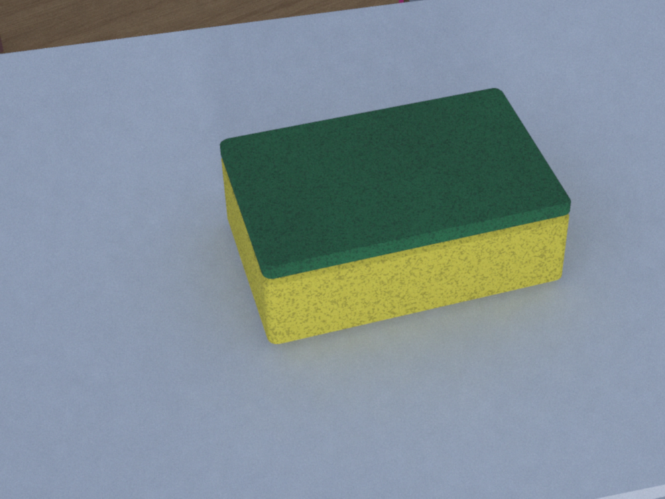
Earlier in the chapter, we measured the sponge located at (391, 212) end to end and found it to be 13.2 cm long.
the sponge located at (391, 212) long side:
13.2 cm
